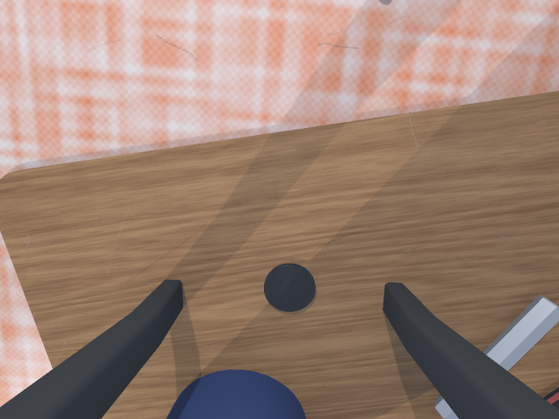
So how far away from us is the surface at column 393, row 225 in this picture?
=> Roughly 119 millimetres
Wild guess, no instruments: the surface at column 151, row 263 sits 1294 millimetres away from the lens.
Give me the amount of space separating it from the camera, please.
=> Roughly 123 millimetres
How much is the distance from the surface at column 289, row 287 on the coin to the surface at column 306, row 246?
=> Roughly 17 millimetres
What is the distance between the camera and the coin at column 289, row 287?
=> Roughly 123 millimetres
